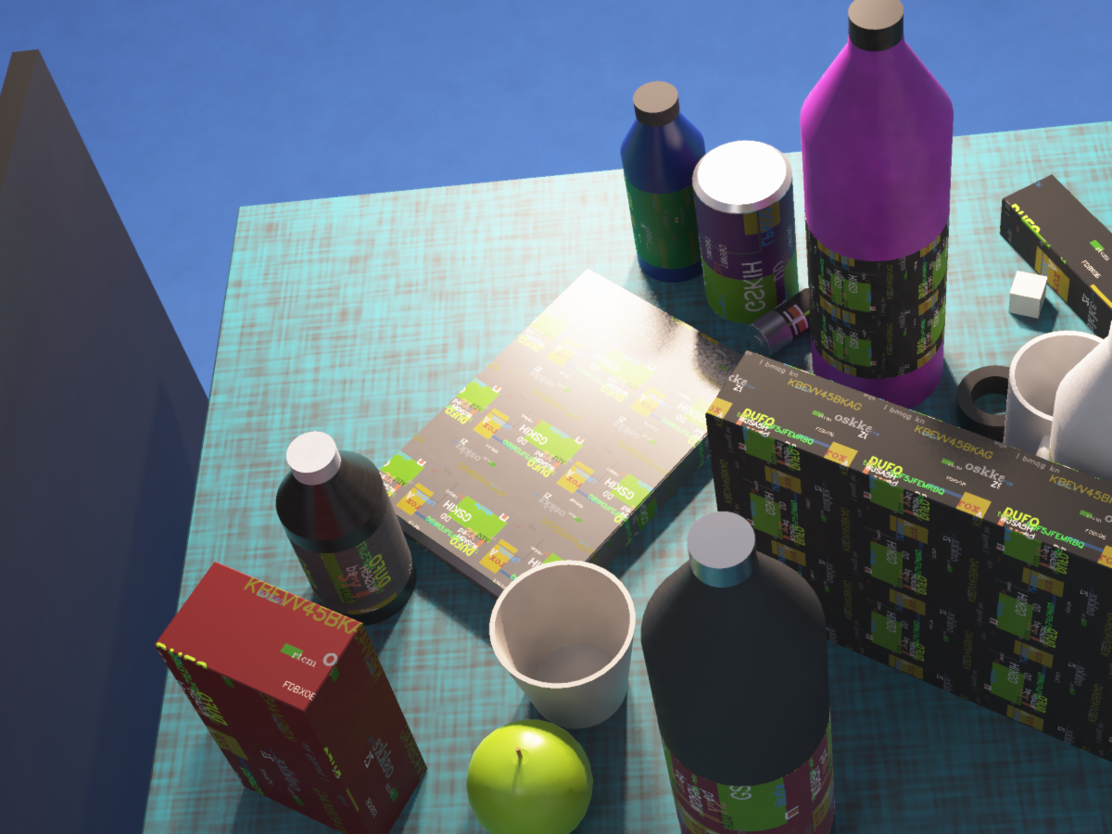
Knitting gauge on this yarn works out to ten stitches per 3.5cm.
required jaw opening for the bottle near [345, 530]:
6.5cm
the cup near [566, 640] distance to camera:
112.9cm
